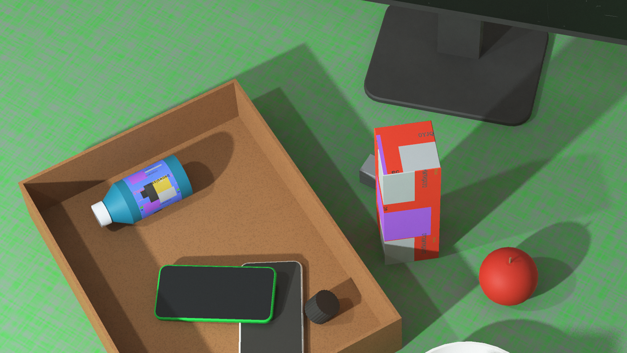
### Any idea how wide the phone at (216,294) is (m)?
Approx. 0.07 metres.

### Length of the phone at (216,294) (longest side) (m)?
Approx. 0.14 metres.

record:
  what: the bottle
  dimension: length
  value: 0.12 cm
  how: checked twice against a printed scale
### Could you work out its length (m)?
That 0.12 cm doesn't fit this picture. I'd estimate 0.12 metres.

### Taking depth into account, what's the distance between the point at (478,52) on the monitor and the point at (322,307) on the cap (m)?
Approx. 0.43 metres.

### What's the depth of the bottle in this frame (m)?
Approx. 1.98 metres.

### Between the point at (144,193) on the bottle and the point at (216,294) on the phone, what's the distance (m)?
Approx. 0.16 metres.

